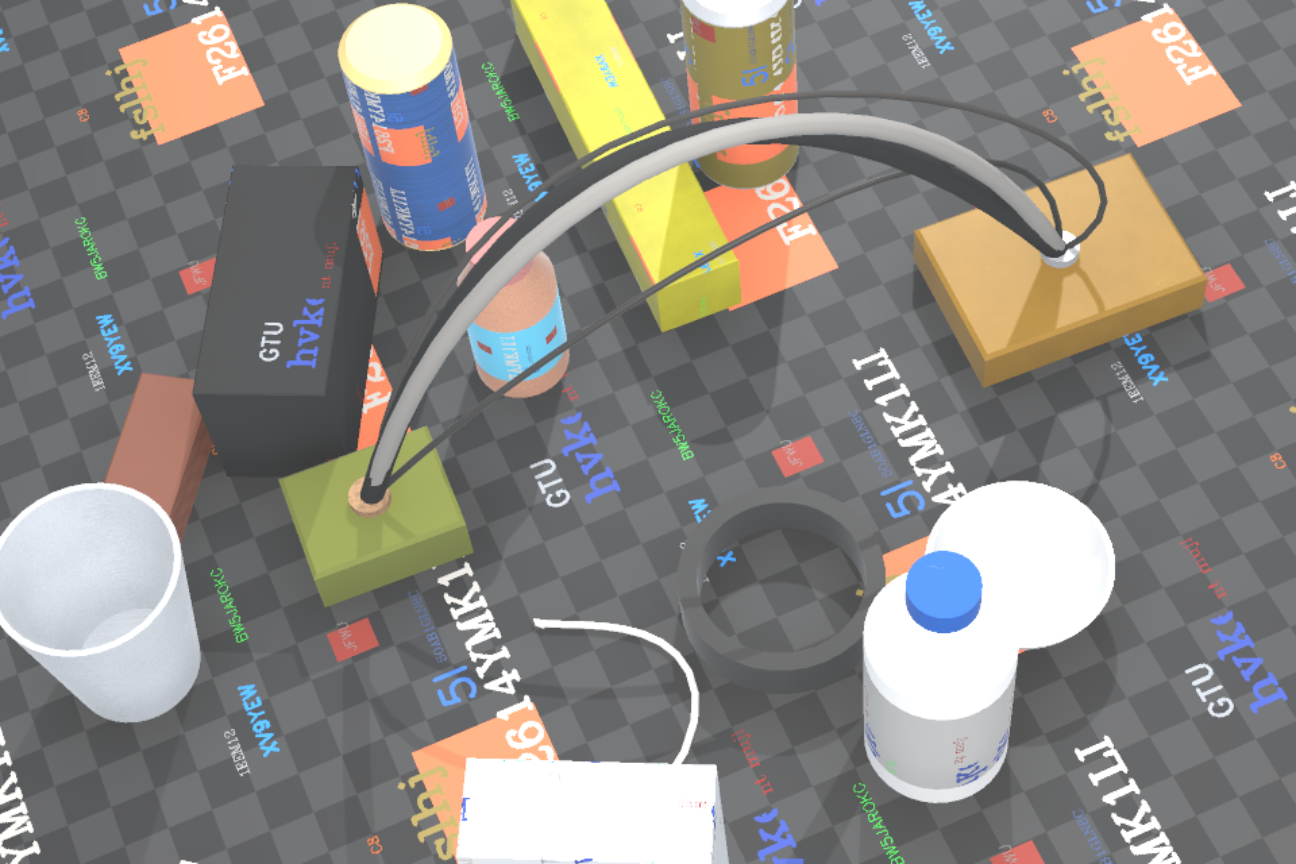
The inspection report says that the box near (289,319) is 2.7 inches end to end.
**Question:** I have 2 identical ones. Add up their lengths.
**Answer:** 5.4 inches

